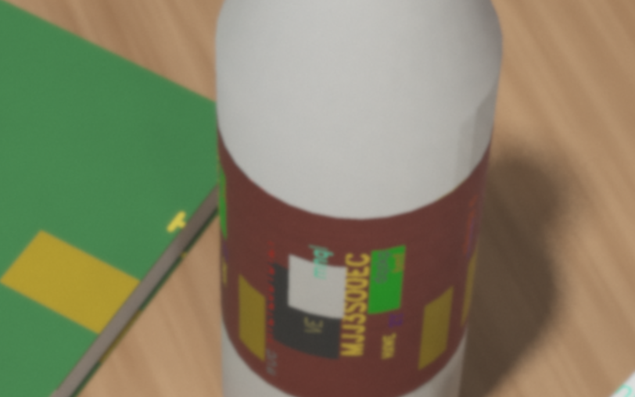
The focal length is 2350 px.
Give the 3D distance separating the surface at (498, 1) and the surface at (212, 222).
Around 11.4 centimeters
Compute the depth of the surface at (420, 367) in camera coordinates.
Around 54.7 centimeters
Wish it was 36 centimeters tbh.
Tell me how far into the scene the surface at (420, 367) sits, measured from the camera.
Around 54.7 centimeters
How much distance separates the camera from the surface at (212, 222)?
Around 63.1 centimeters
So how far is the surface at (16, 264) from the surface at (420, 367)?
Around 11.8 centimeters
